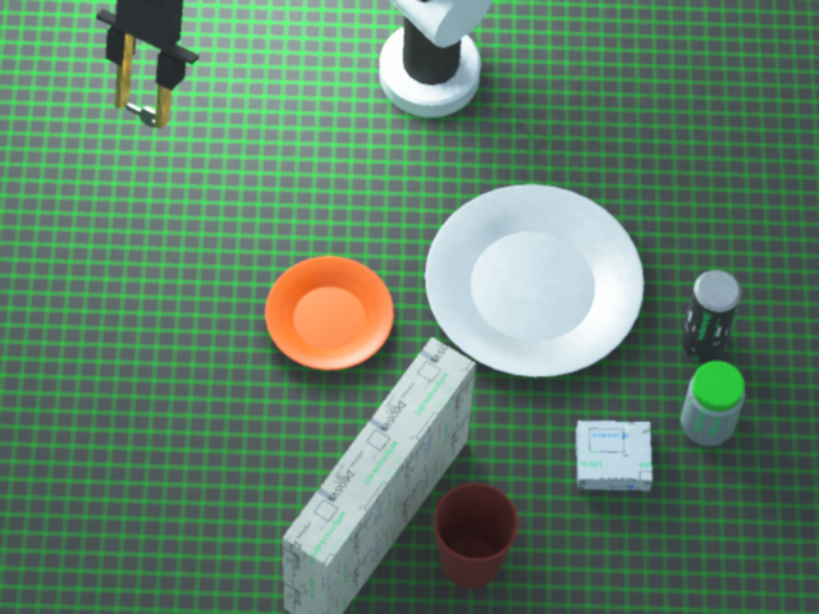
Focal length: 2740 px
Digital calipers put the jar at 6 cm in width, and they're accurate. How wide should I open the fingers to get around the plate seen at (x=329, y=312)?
15 cm.

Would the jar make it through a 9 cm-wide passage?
Yes.

